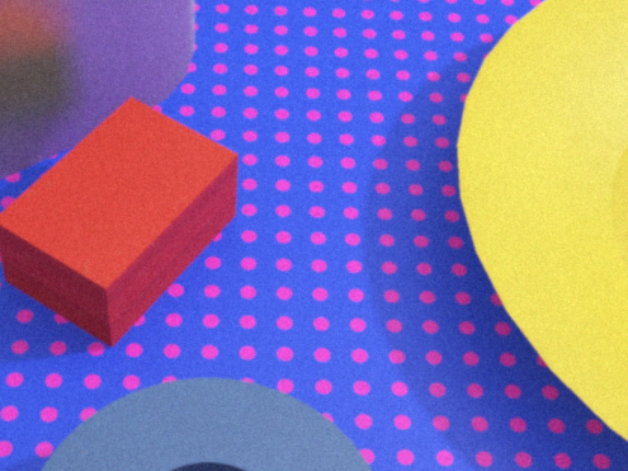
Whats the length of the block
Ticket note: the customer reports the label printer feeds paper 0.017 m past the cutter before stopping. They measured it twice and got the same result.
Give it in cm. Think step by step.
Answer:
Distance from the camera ≈ 28.0 cm
Opposite edges: (37, 300), (195, 131)
Apparent span = √((195 - 37)² + (300 - 131)²) = 231 px
Focal length ≈ 1160 px
Actual span = distance from the camera × apparent span / focal length = 28.0 × 231 / 1160 = 5.6 cm
